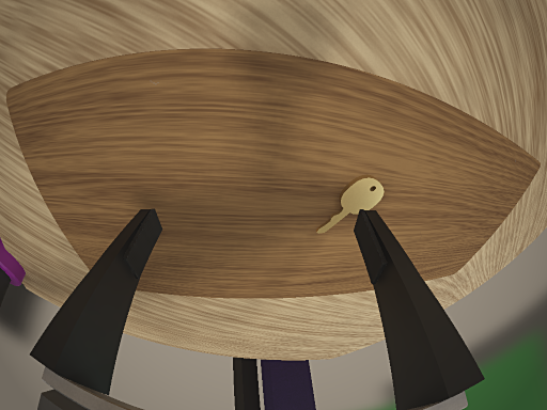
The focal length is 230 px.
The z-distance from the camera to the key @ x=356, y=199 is 5 in.
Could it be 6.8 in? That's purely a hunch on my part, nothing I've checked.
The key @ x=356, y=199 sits 5 in from the camera.
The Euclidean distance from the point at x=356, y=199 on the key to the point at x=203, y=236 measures 3.8 in.
